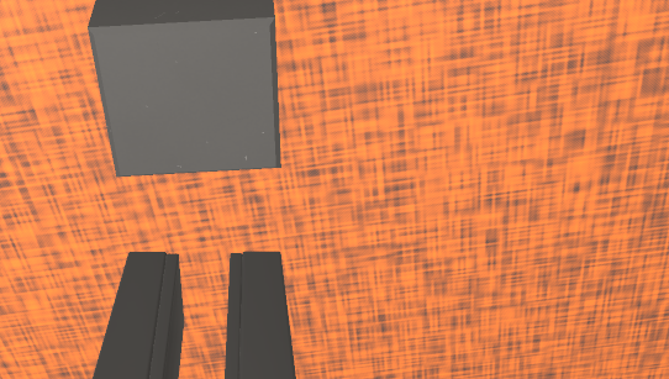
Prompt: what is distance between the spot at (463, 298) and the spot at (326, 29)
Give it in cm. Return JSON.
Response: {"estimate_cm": 11.5}

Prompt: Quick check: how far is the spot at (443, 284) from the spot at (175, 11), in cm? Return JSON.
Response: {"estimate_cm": 14.6}

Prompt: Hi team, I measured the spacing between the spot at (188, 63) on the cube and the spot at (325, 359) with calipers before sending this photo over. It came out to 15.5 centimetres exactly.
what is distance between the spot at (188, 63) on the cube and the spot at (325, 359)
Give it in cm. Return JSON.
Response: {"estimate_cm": 15.5}

